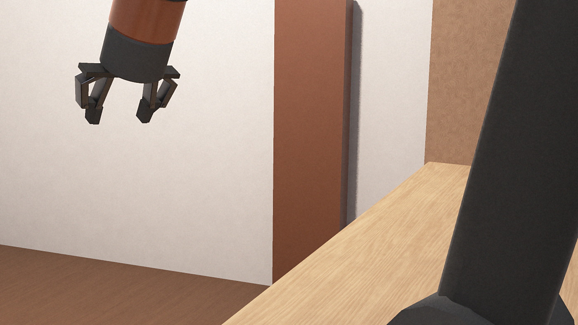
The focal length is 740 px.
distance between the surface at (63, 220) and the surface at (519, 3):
3.511 meters
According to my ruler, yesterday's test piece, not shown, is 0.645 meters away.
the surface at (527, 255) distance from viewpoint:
0.476 meters
